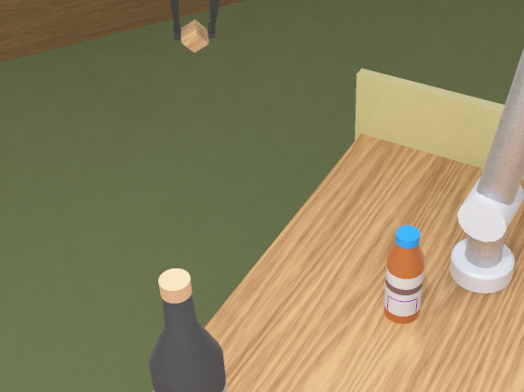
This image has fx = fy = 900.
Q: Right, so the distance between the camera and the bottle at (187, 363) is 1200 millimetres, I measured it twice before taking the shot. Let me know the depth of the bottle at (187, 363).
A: 1200 millimetres
